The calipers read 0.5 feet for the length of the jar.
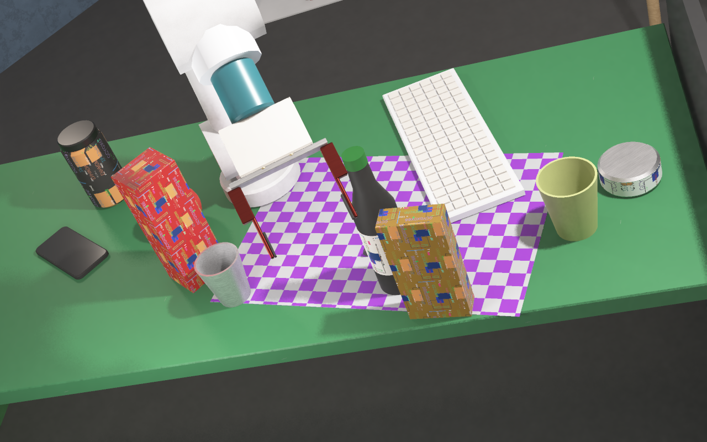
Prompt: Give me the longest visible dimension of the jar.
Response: 0.5 feet.

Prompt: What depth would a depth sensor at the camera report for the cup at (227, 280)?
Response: About 4.7 feet.

